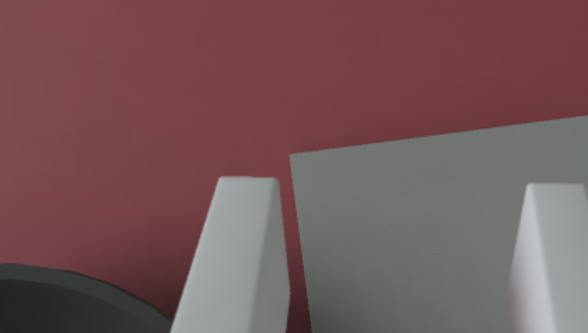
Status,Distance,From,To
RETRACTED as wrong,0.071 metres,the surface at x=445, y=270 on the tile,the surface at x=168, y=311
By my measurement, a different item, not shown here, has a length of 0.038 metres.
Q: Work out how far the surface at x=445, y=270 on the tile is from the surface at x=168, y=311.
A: approx. 0.064 metres
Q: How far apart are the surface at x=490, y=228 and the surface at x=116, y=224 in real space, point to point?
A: approx. 0.085 metres
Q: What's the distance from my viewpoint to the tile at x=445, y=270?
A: approx. 0.183 metres
